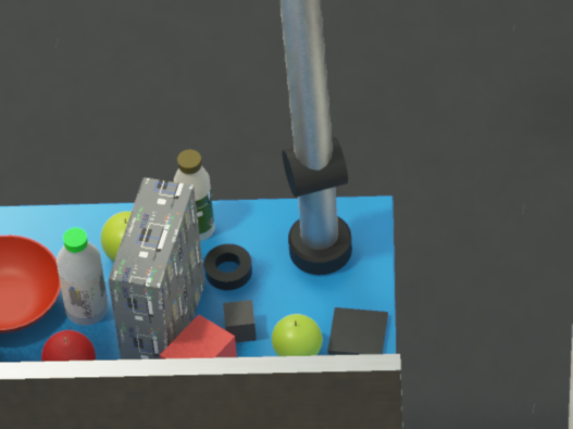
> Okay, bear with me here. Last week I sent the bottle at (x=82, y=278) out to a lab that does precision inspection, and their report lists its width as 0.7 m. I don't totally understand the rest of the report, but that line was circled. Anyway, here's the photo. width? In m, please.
0.7 m can't be right. It looks like about 0.05 m.
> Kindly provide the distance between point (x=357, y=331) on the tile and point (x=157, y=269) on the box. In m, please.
Approx. 0.31 m
